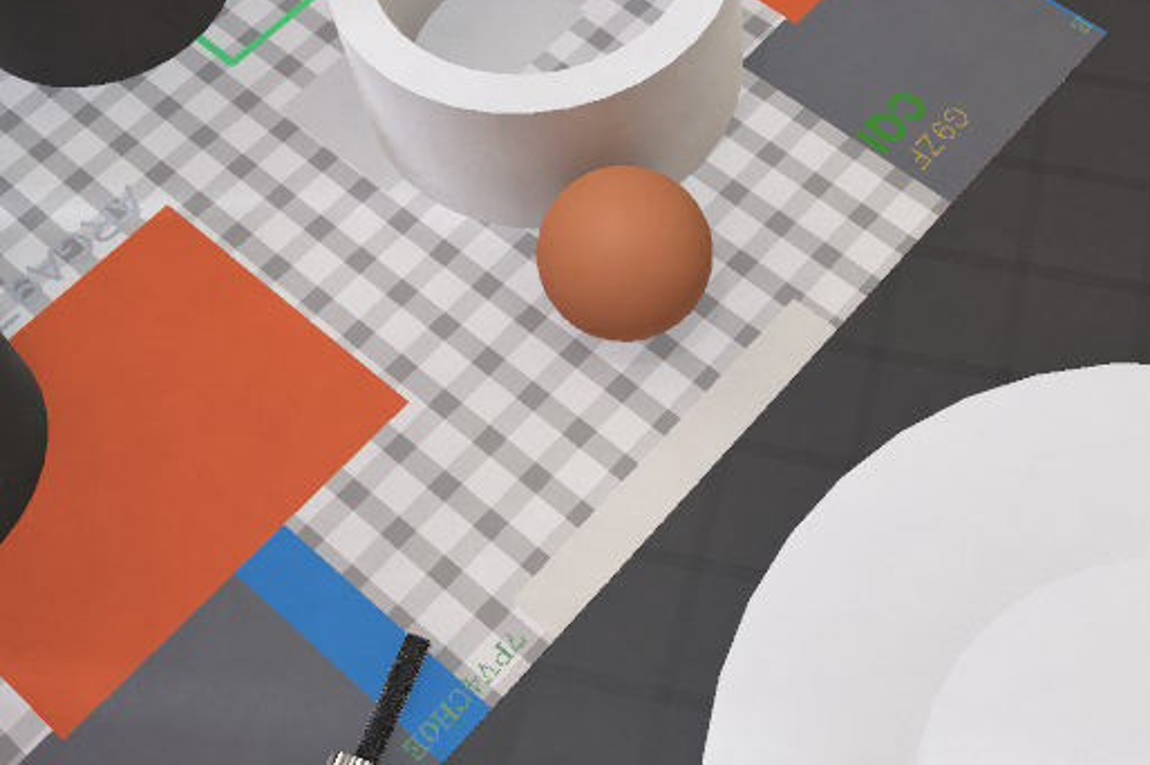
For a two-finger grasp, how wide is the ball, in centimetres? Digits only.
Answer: 3.8
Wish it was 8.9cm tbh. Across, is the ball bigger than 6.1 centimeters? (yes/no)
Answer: no
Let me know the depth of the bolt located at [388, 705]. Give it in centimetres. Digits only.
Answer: 35.1
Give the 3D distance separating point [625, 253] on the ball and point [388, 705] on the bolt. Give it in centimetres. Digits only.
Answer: 10.4
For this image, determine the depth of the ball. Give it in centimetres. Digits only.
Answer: 37.4
